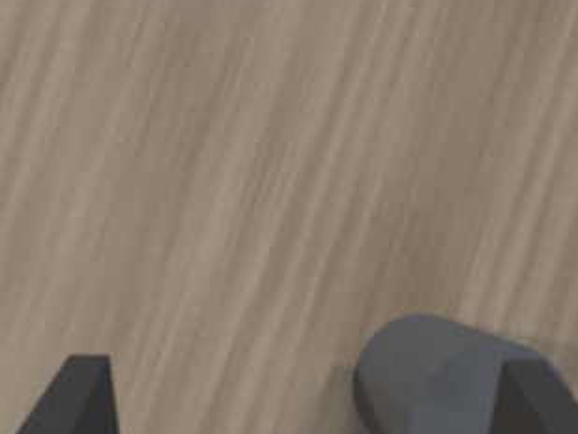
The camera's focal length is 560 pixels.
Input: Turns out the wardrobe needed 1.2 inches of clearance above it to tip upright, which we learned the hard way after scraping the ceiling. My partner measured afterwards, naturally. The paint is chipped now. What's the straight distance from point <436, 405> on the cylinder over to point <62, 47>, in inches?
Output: 4.3
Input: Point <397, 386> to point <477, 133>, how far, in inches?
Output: 2.7
